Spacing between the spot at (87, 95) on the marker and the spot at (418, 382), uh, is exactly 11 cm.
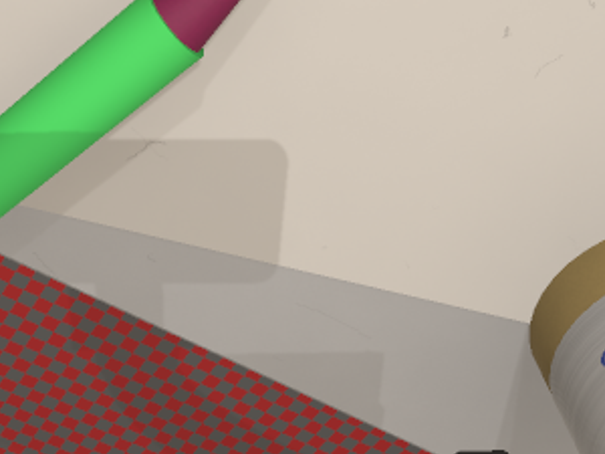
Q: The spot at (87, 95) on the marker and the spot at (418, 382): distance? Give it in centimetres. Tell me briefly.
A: According to the information above, 11 cm.
